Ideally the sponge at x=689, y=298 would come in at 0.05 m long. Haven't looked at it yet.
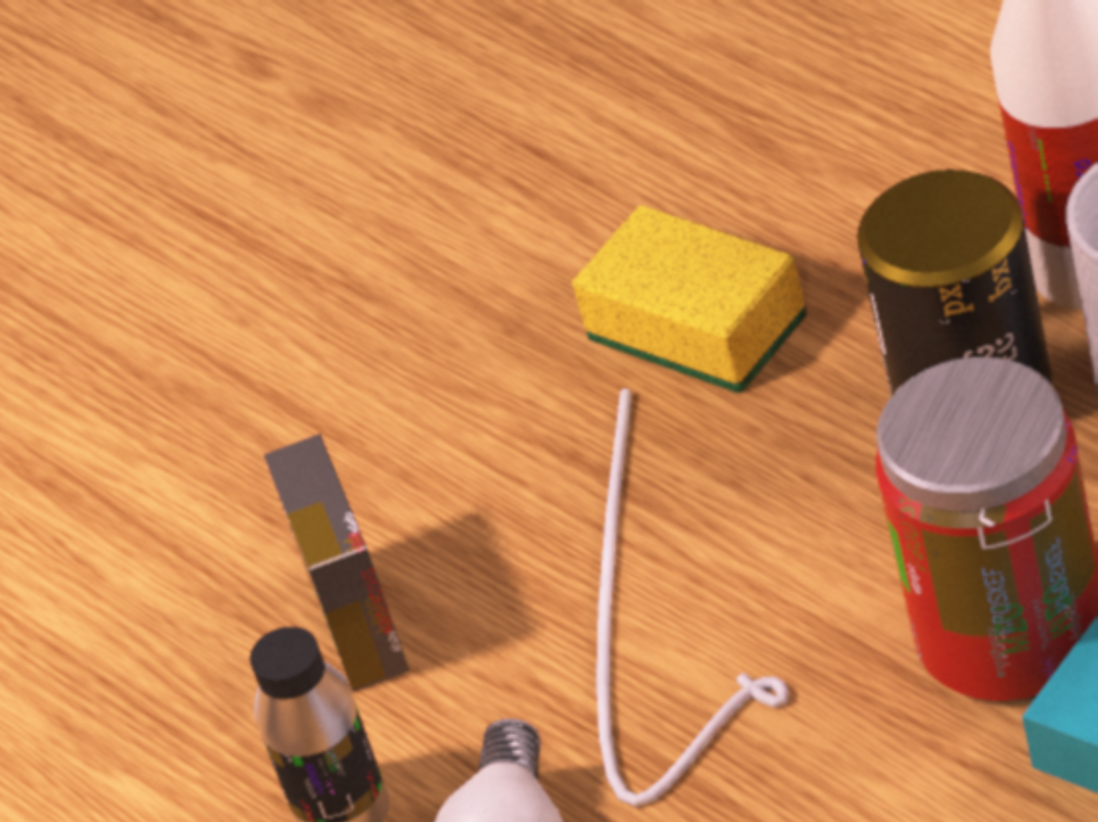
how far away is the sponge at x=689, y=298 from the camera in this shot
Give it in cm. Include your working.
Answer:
Actual span ≈ 9.9 cm
Opposite edges: (590, 262), (788, 333)
Span in pixels = √((788 - 590)² + (333 - 262)²) = 210 px
Focal length ≈ 4600 px
Depth = focal length · actual span / span in pixels = 4600 · 9.9 / 210 = 216.9 cm
